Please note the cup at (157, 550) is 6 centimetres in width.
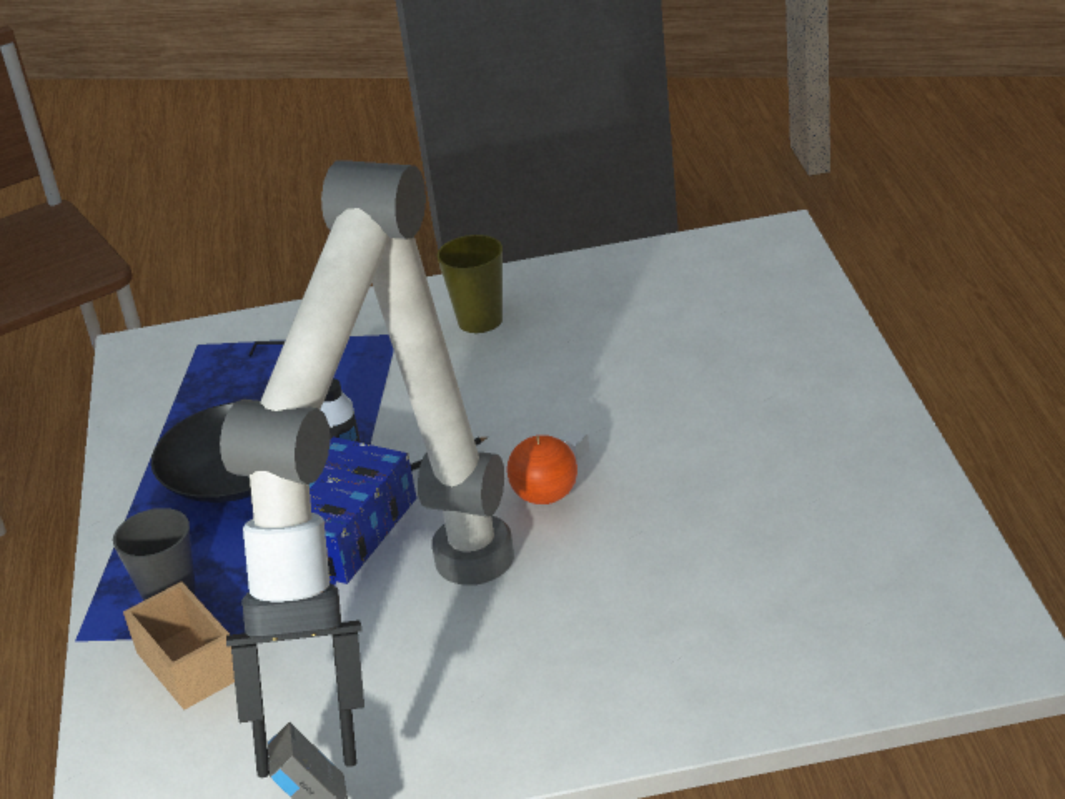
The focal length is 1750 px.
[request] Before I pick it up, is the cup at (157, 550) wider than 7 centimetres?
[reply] no
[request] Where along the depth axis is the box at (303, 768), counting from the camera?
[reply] 127 centimetres.
